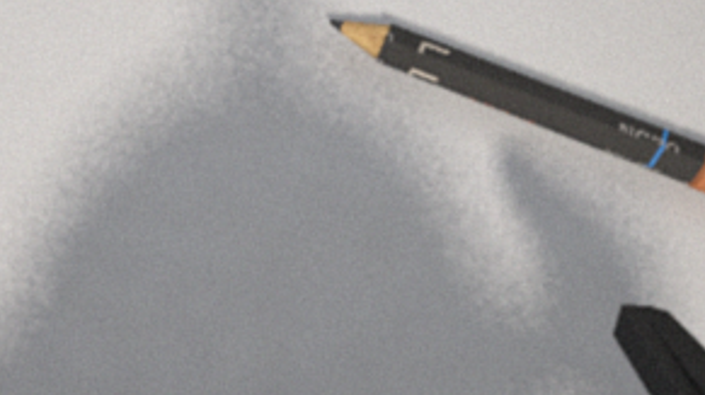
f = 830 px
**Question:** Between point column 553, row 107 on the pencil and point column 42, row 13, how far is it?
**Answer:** 107 millimetres

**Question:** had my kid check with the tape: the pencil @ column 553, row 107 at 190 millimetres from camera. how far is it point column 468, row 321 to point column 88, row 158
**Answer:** 84 millimetres

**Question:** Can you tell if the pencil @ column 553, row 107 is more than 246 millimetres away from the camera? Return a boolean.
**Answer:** false

